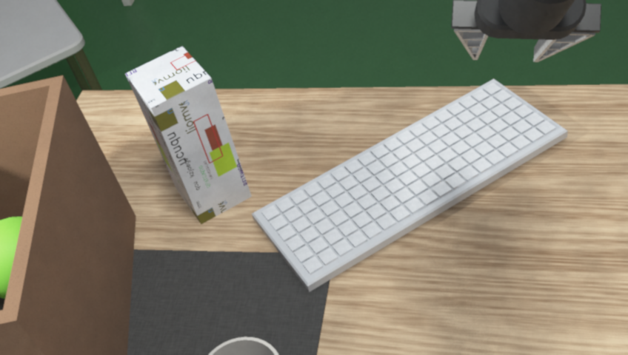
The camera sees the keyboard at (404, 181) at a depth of 0.86m.
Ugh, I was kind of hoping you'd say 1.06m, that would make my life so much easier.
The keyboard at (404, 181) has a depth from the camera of 0.86m.
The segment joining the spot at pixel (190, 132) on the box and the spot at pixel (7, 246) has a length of 0.22m.
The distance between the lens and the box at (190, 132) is 0.81m.
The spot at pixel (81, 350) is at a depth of 0.67m.
